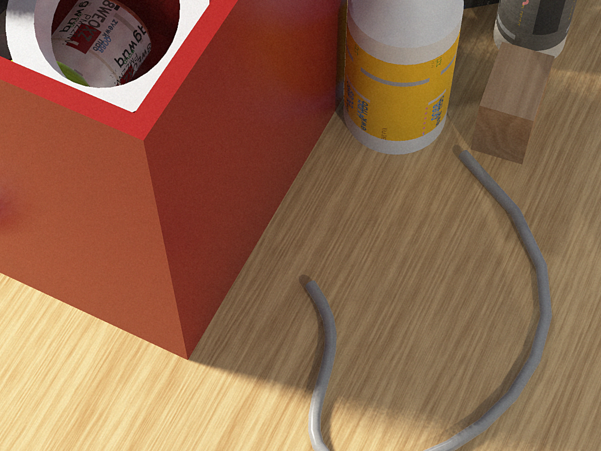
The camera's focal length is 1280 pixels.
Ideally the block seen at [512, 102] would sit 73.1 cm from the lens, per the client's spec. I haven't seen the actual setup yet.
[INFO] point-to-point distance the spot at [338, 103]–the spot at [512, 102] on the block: 11.3 cm
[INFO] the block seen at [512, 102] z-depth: 74.4 cm
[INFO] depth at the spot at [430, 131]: 77.1 cm
